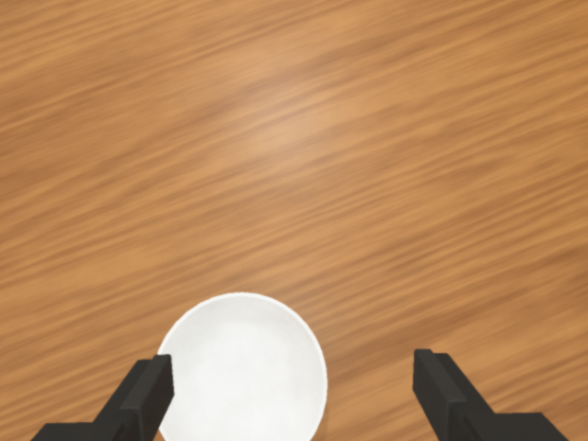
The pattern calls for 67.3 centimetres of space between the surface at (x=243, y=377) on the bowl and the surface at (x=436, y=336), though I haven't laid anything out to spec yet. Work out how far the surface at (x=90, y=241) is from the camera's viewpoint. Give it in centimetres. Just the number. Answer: 40.3
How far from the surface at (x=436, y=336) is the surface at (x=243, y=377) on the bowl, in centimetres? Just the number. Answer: 19.4
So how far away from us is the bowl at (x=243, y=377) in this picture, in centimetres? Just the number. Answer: 36.9
